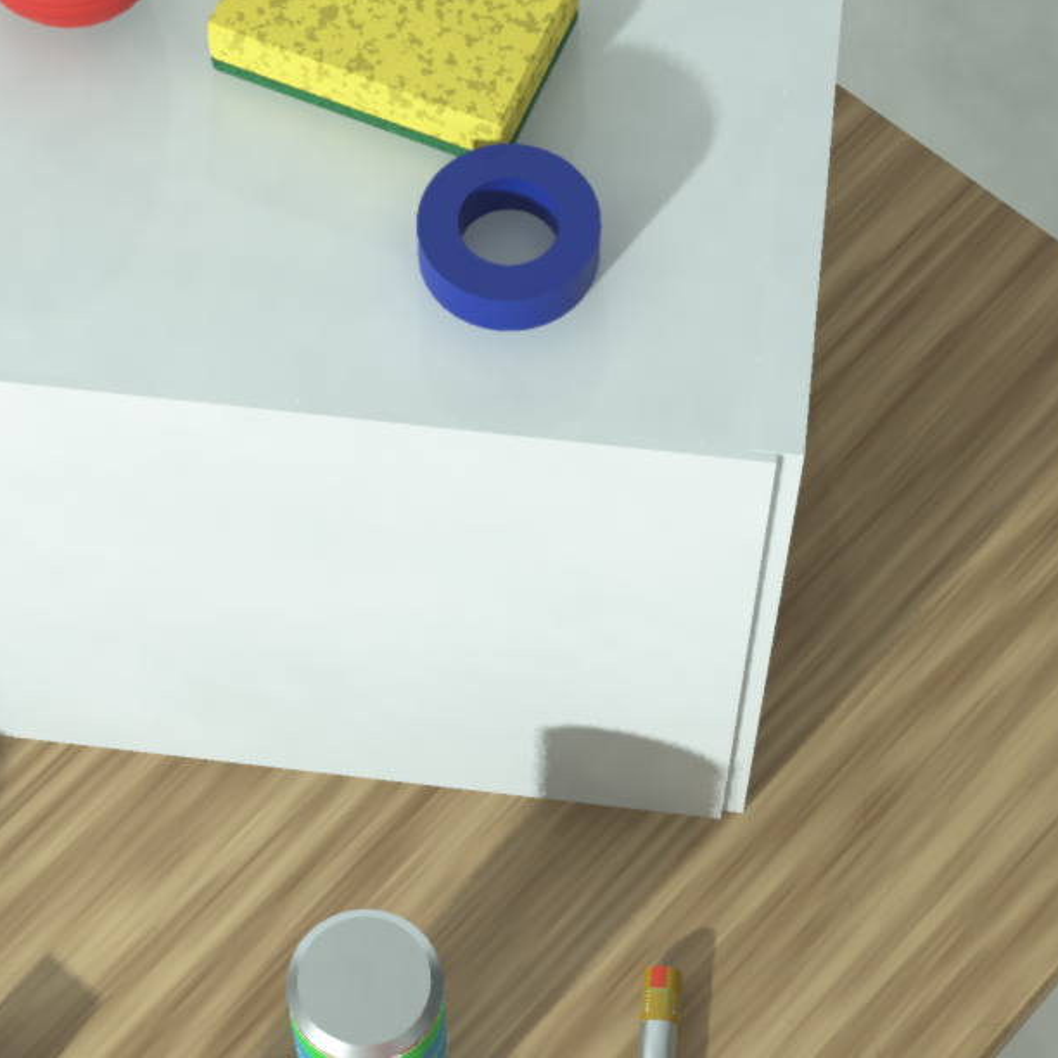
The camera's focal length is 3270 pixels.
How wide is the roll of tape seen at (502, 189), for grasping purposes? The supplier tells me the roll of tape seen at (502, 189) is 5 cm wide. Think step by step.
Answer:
Physical size ≈ 5.0 cm (from the question)
So the width is 5.0 cm.
